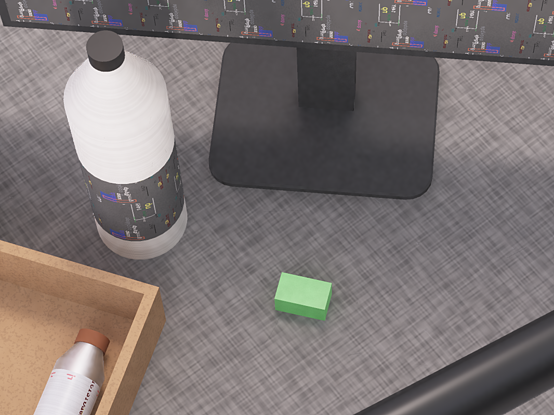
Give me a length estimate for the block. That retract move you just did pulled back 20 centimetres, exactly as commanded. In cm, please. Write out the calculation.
Depth ≈ 162.4 cm
Edges: (276, 290), (329, 302)
Apparent size = sqrt((329 - 276)^2 + (302 - 290)^2) = 54 px
Focal length ≈ 1740 px
Real size = depth * apparent size / focal length = 162.4 * 54 / 1740 = 5.0 cm
